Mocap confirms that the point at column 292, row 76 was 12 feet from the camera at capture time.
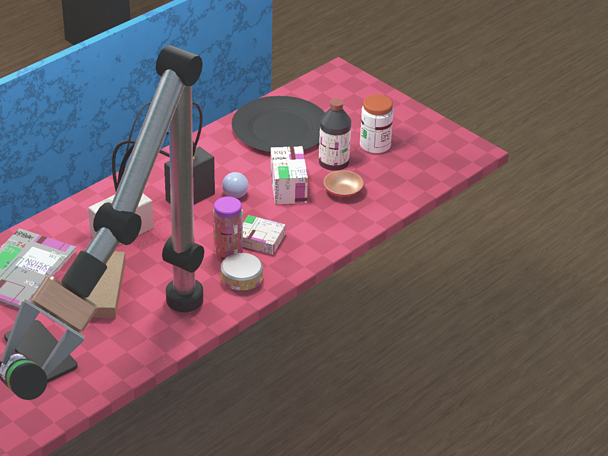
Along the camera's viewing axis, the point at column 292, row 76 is 12 feet out.
